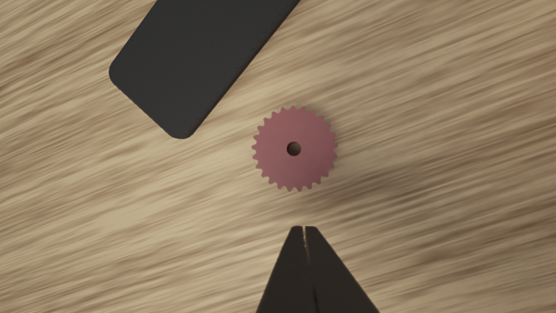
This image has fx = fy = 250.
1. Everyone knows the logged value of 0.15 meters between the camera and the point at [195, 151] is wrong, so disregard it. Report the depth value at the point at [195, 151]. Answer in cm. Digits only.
17.4
